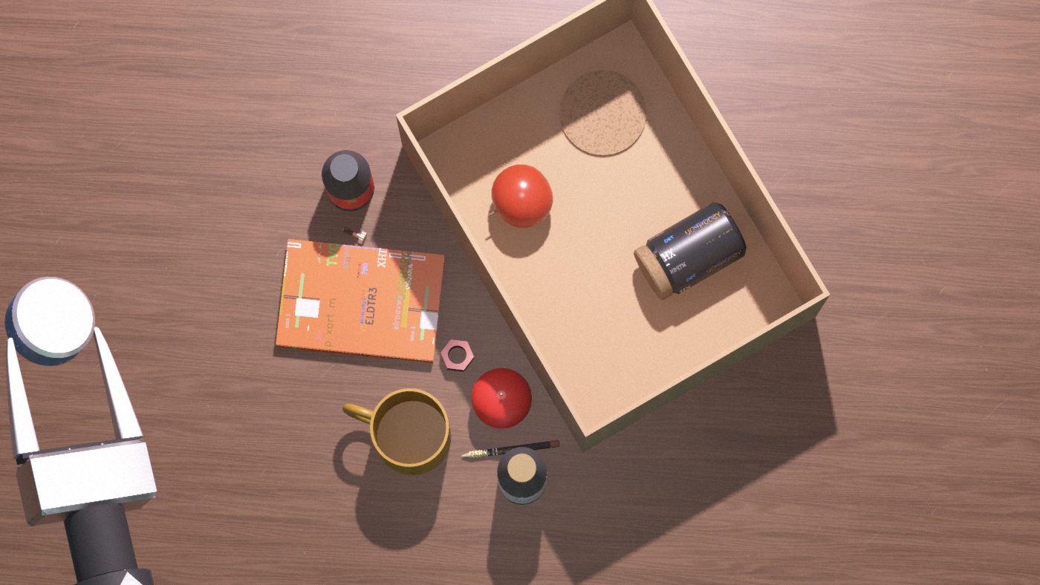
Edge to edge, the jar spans 7 cm.
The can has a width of 9 cm.
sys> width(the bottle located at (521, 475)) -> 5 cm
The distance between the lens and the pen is 330 cm.
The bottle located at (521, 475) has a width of 5 cm.
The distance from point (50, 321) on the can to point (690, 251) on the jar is 70 cm.
